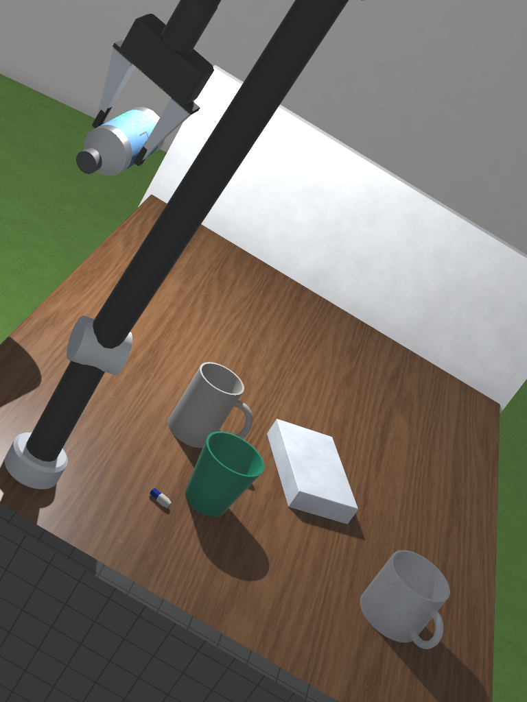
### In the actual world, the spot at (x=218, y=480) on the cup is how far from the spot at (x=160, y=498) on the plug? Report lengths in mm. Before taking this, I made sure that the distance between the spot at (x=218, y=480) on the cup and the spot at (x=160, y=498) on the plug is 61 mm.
61 mm

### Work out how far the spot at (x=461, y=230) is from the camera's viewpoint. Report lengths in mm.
about 1762 mm

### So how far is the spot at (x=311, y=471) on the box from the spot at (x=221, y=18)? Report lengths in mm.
about 2283 mm

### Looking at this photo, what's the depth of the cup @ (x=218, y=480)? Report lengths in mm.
about 1204 mm

